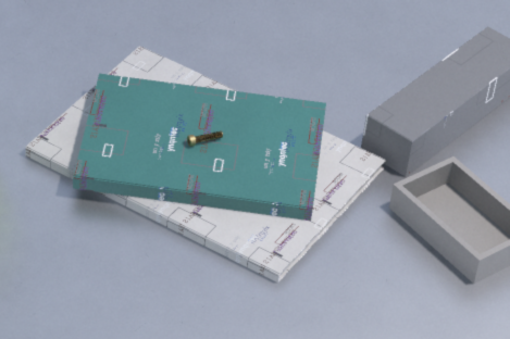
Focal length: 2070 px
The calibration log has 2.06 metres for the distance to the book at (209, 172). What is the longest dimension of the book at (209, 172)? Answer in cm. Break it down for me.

Distance = 206.0 cm (as stated)
Edges: (85, 131), (317, 161)
Size in pixels = √((317 − 85)² + (161 − 131)²) = 234 px
Actual size = distance × size in pixels / focal length = 206.0 × 234 / 2070 = 23.3 cm
